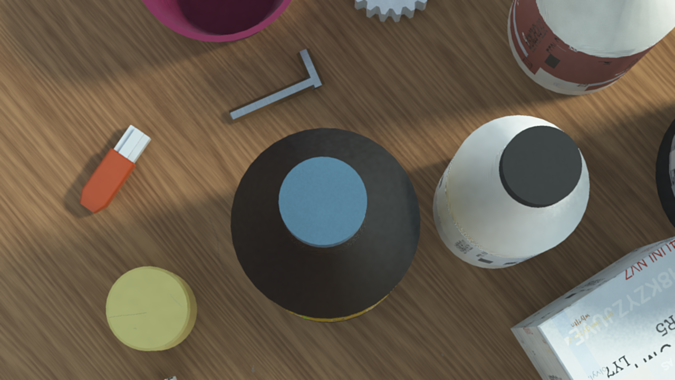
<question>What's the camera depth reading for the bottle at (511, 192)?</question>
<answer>0.718 m</answer>
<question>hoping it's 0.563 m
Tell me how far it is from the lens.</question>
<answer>0.718 m</answer>
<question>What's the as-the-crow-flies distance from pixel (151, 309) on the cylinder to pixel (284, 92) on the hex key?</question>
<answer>0.13 m</answer>
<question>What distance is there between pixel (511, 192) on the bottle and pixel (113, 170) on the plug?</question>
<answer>0.278 m</answer>
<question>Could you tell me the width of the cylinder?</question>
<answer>0.044 m</answer>
